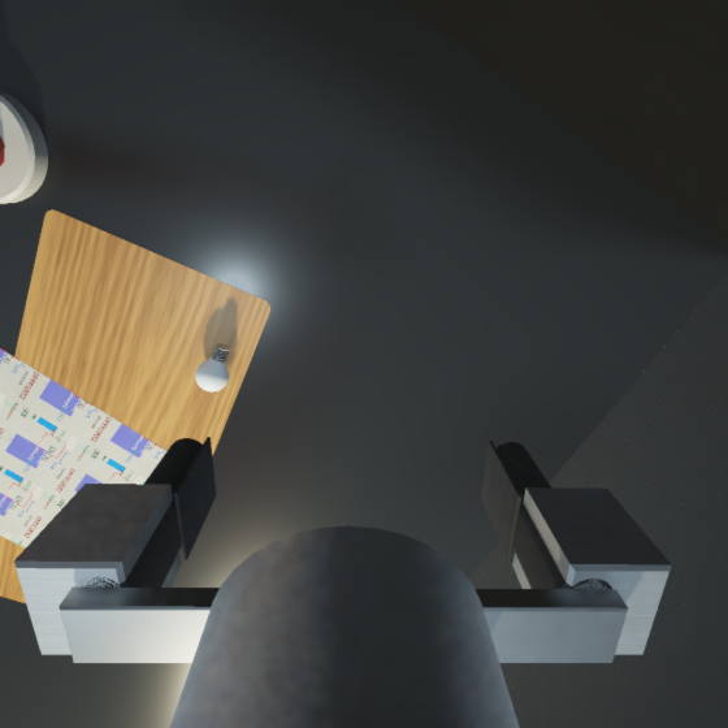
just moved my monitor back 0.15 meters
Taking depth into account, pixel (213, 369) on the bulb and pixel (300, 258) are 0.132 meters apart.
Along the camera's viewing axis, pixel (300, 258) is 0.428 meters out.
